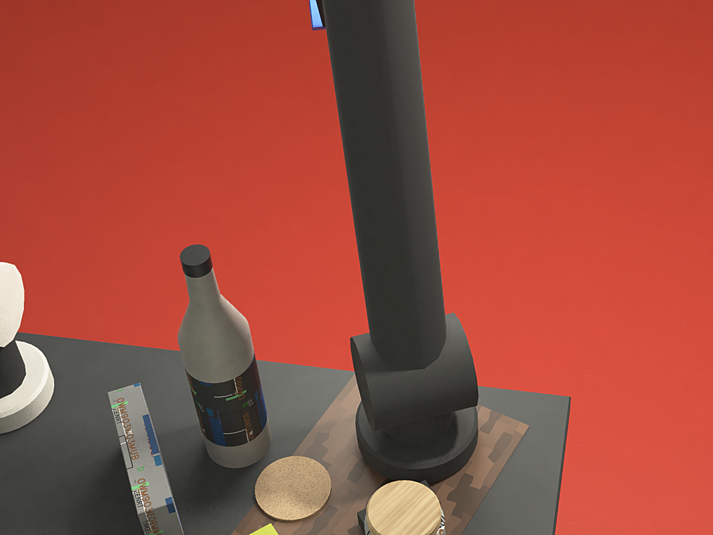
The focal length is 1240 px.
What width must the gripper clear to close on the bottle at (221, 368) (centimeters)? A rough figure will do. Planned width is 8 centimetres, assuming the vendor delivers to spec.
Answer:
About 7 centimetres
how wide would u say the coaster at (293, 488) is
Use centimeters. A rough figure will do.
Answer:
About 8 centimetres
